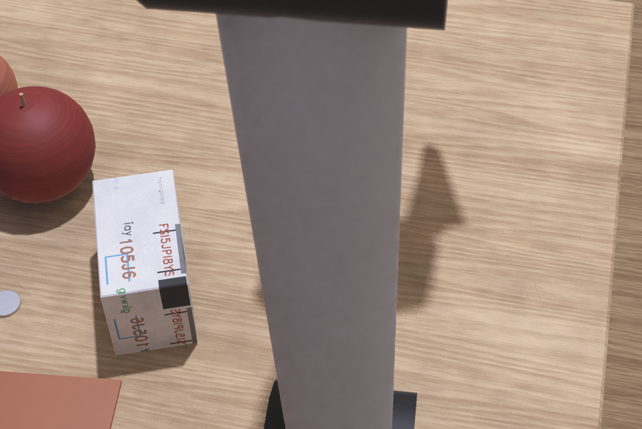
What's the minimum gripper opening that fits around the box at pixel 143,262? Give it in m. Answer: 0.051 metres
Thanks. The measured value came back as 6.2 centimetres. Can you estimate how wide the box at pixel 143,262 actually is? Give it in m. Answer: 0.062 metres
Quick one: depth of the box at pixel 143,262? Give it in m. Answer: 0.85 metres
